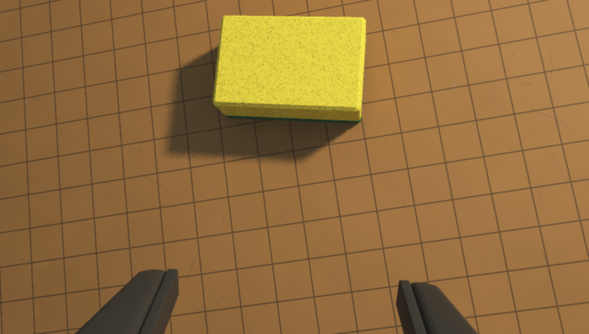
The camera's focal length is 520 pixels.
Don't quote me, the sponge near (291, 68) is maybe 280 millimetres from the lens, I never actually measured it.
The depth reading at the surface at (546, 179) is 320 millimetres.
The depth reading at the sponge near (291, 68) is 319 millimetres.
